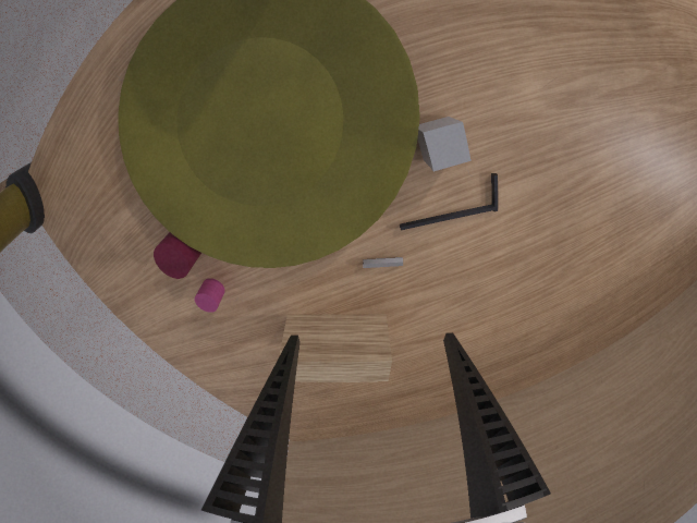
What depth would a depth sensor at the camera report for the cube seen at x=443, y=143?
6.1 inches
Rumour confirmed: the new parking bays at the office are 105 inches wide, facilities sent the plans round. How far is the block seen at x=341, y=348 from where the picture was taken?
9.7 inches
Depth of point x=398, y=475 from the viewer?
16.2 inches
